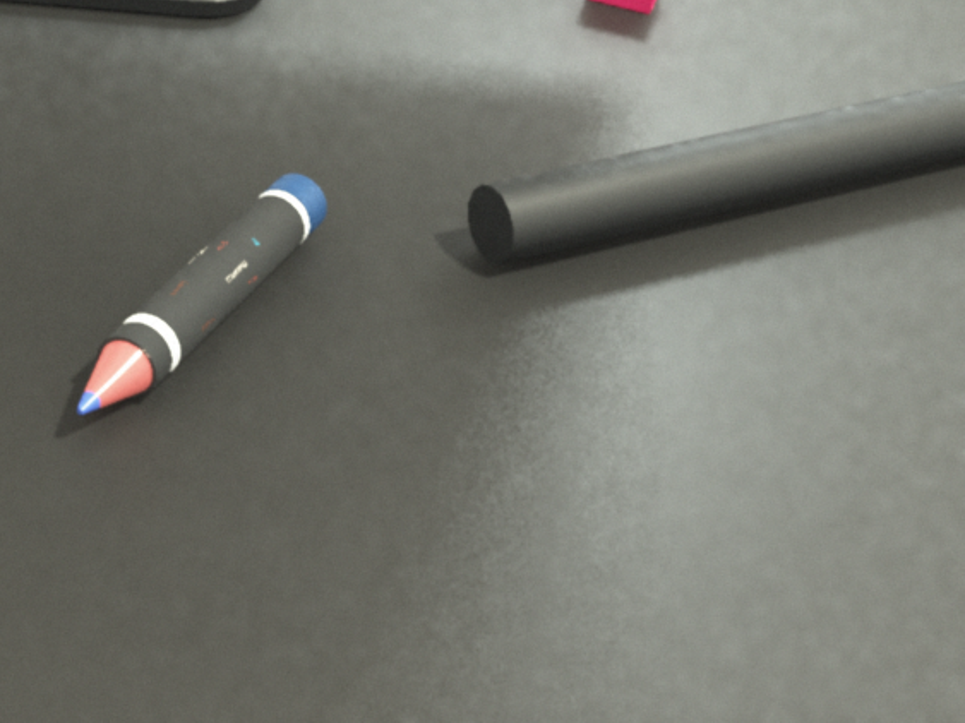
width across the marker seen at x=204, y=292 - 1.8 cm
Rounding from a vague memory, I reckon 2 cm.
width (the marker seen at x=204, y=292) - 1.8 cm
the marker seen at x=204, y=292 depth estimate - 73 cm
